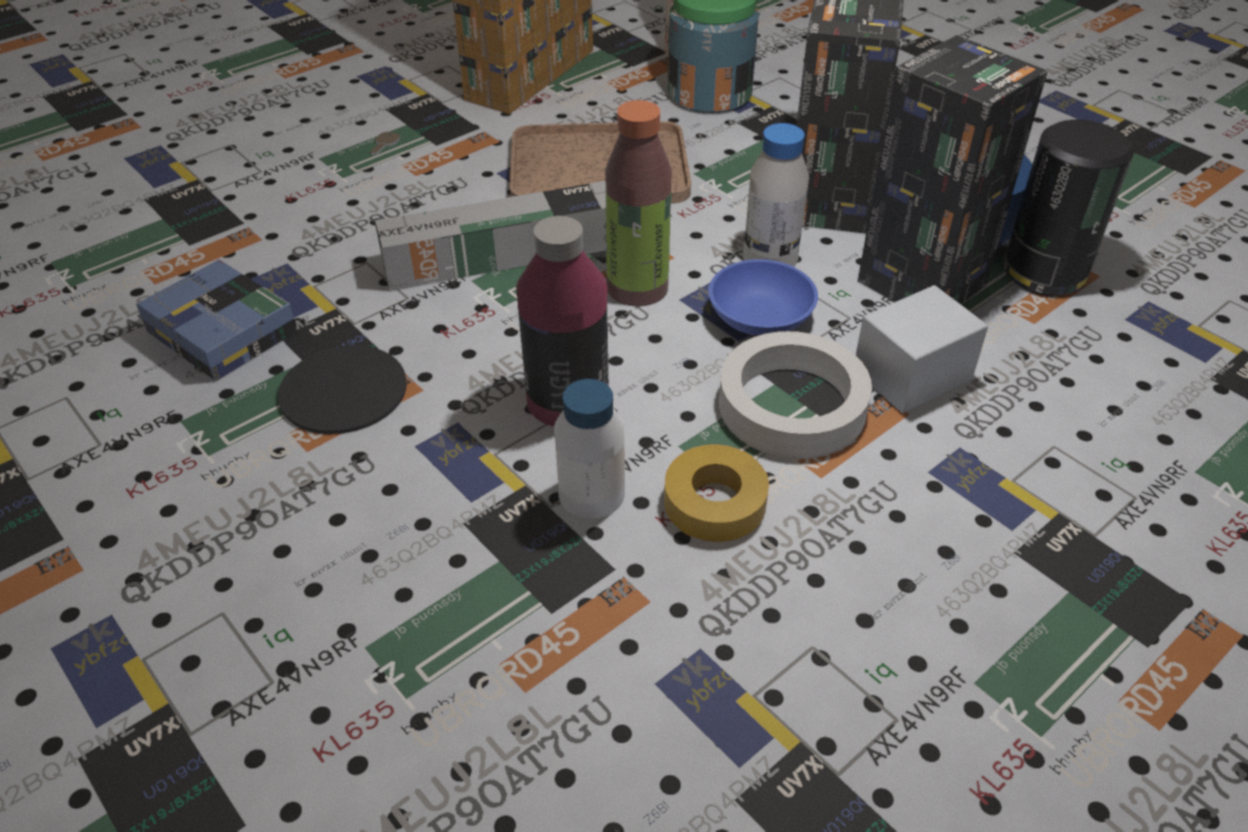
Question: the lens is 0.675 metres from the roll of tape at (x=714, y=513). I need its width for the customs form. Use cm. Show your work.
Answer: Distance from the camera = 67.5 cm, as given
Edges: (664, 493), (768, 493)
Size in the image = 768 - 664 = 104 px
Focal length ≈ 1080 px
True size = distance from the camera * size in the image / focal length = 67.5 * 104 / 1080 = 6.5 cm
